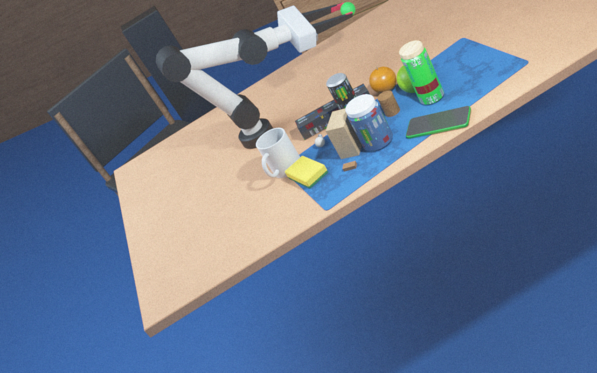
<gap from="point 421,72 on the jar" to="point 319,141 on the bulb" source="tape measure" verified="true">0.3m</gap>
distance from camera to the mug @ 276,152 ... 1.78m
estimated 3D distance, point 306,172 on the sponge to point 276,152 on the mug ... 0.09m
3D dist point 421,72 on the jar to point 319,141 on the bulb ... 0.3m
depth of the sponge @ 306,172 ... 1.75m
